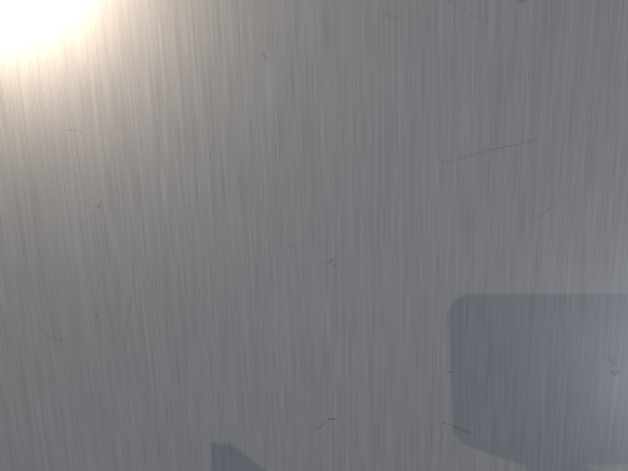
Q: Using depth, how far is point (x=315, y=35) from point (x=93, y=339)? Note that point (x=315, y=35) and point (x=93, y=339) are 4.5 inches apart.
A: 4.5 inches
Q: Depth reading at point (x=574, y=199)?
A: 7.7 inches
